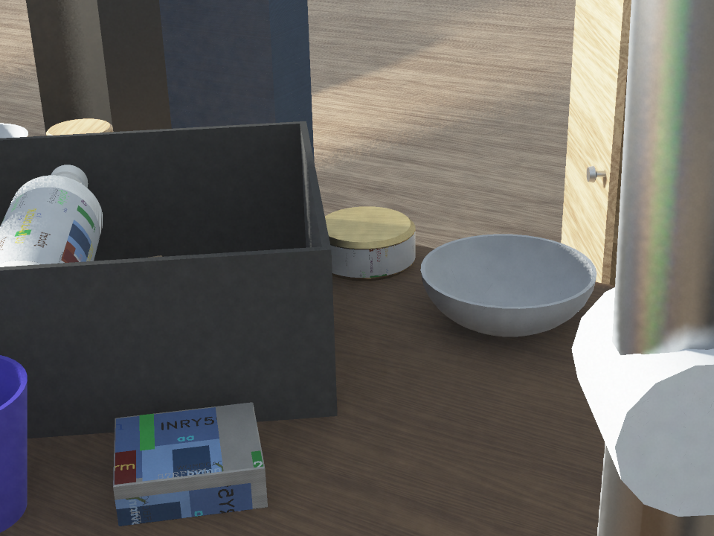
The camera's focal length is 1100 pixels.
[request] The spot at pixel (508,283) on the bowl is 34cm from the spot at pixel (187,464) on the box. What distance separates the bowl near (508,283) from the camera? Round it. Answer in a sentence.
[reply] It's 87cm away.
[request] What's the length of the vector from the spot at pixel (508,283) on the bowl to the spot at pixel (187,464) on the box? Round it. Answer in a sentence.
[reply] I get 34cm.
